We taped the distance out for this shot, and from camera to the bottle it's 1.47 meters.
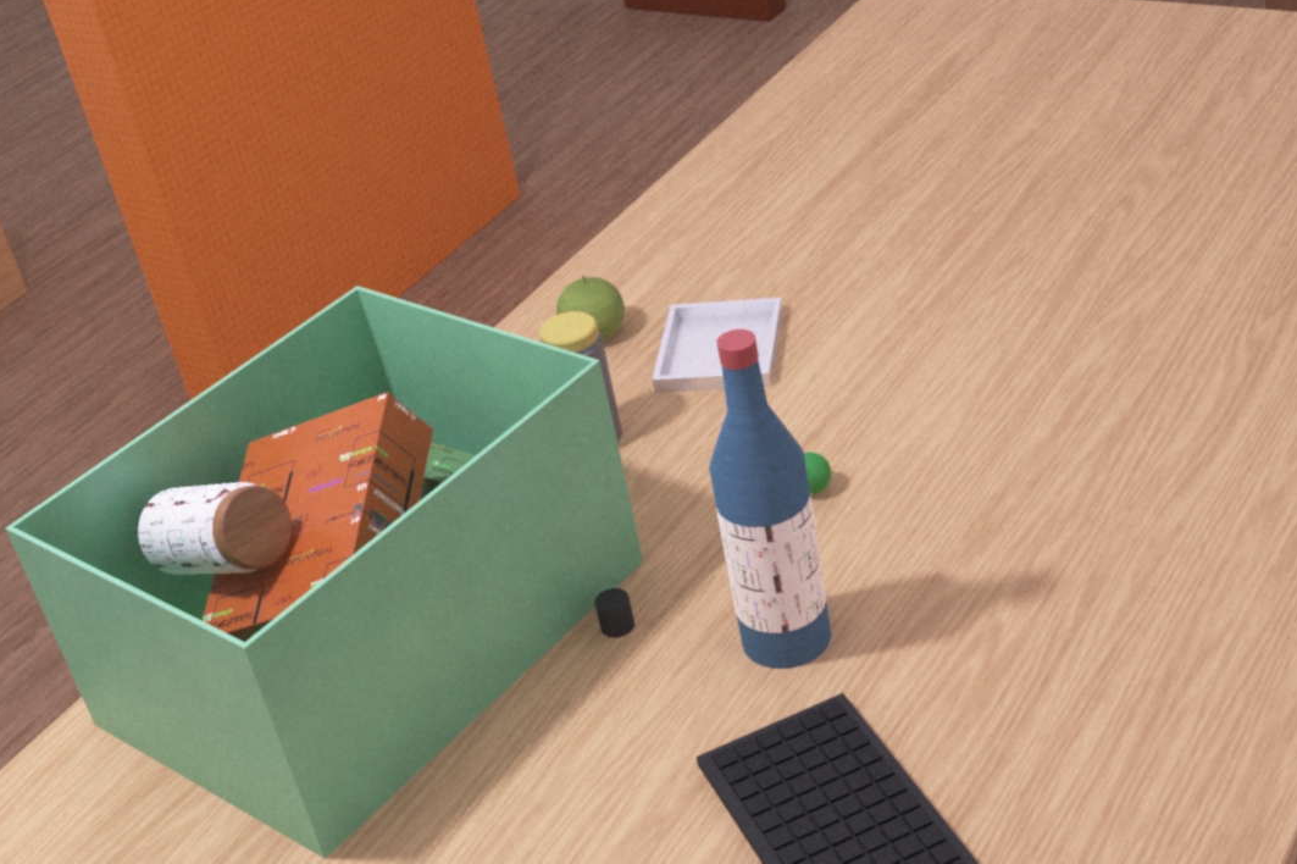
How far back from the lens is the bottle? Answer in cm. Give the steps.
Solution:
Depth = 147.0 cm (your figure)
No estimate is needed, so the answer is 147.0 cm.
